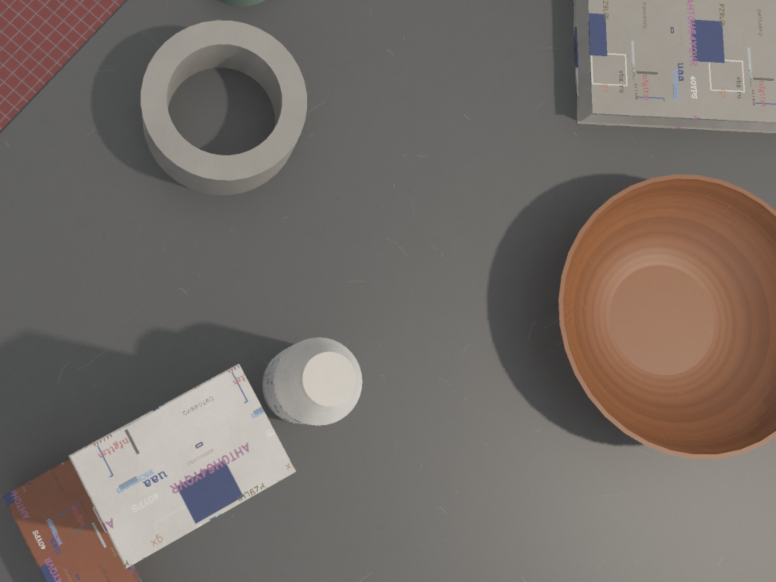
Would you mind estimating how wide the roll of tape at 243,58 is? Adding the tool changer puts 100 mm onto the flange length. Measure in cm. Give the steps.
Depth ≈ 68.0 cm
Endpoints: (141, 107), (306, 107)
Size in the image = 306 - 141 = 165 px
Focal length ≈ 1040 px
Actual size = depth × size in the image / focal length = 68.0 × 165 / 1040 = 10.8 cm
